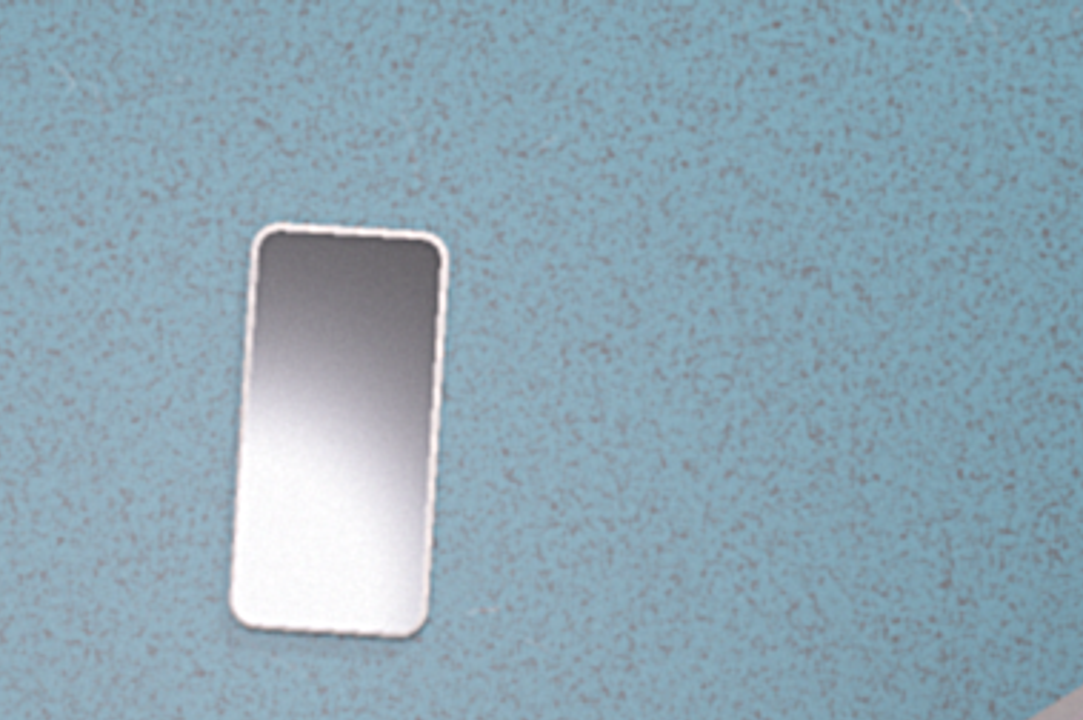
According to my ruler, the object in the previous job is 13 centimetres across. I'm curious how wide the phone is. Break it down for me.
Depth ≈ 366.0 cm
Edge pixels: (240, 424), (434, 436)
Apparent size = √((434 - 240)² + (436 - 424)²) = 194 px
Focal length ≈ 9800 px
Real size = depth × apparent size / focal length = 366.0 × 194 / 9800 = 7.2 cm
